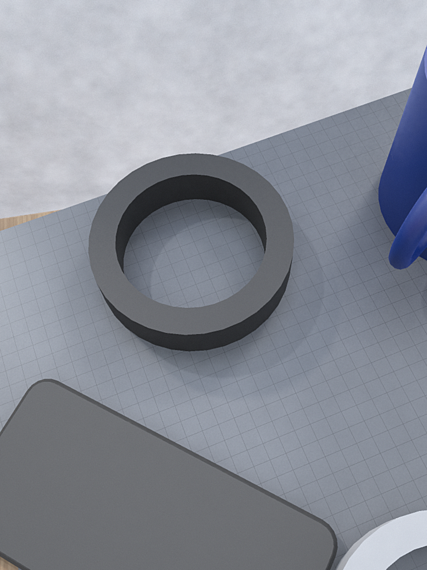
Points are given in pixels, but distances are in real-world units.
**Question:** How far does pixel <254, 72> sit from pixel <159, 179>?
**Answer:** approximately 17 inches

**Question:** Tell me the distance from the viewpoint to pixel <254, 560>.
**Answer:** approximately 10.5 inches

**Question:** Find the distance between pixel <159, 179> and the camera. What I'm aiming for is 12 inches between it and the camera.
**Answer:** approximately 13 inches

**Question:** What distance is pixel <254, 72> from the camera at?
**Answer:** approximately 28.1 inches

